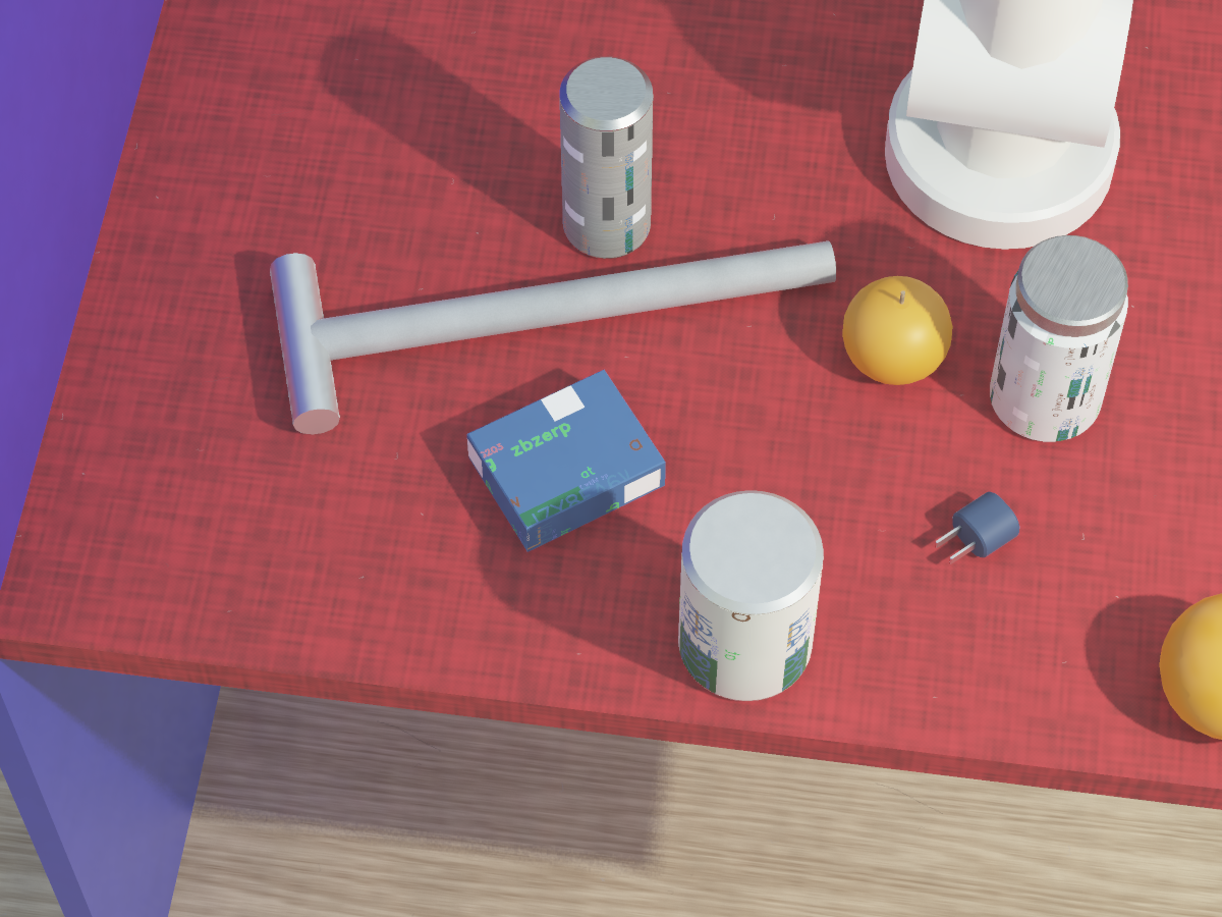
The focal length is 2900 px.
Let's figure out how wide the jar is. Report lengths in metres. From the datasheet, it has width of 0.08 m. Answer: 0.08 m.
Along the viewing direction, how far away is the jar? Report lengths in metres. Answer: 1.99 m.
